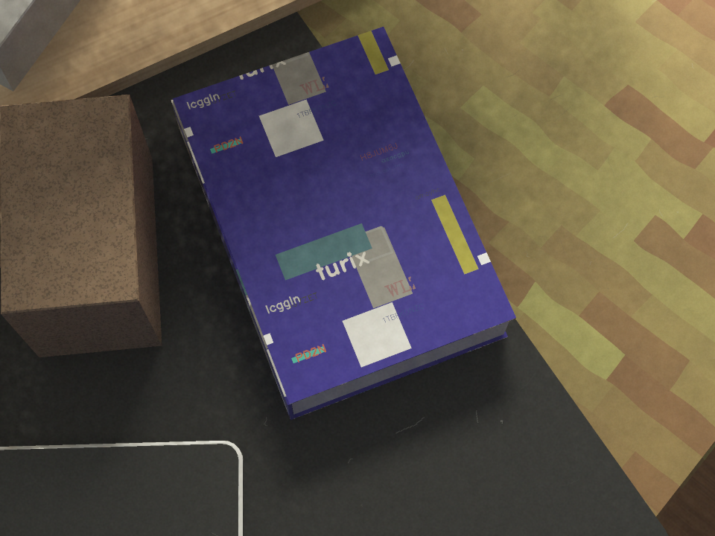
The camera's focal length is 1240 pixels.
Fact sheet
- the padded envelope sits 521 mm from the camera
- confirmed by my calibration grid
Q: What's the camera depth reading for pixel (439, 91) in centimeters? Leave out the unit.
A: 71.2
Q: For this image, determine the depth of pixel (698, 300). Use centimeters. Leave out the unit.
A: 67.1
